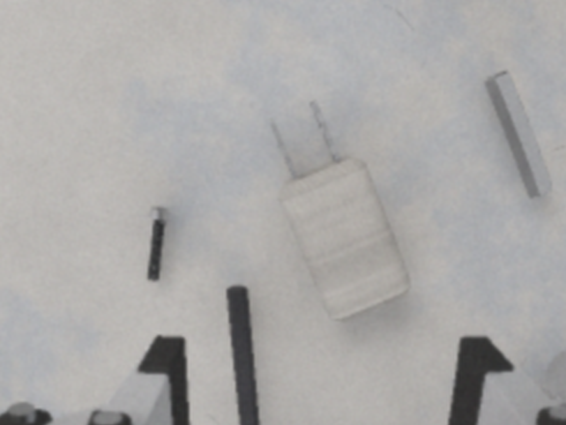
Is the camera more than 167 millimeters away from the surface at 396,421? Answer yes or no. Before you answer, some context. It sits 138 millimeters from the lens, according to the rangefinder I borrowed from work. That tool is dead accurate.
no

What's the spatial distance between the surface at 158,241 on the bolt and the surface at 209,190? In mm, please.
around 17 millimeters

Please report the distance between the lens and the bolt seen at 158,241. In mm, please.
around 126 millimeters

